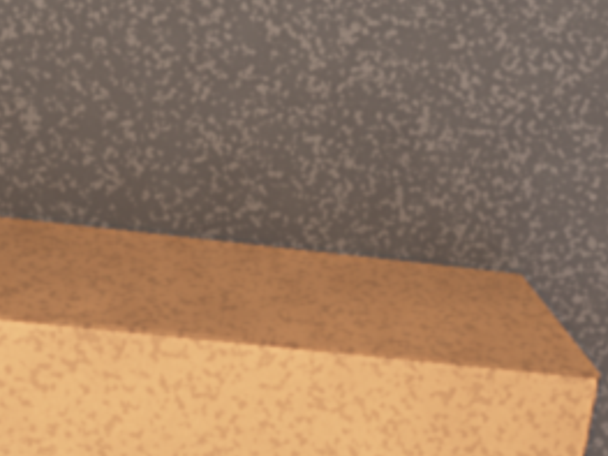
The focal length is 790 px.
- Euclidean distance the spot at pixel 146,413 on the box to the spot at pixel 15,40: 0.108 m.
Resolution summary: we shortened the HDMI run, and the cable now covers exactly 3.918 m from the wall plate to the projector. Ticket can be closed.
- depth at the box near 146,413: 0.161 m.
